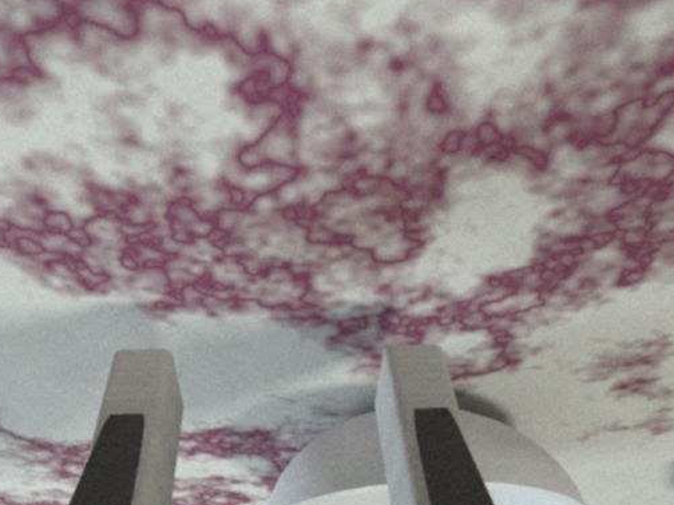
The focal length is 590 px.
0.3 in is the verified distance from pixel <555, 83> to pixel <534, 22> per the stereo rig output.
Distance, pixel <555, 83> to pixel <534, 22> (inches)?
0.3 in.
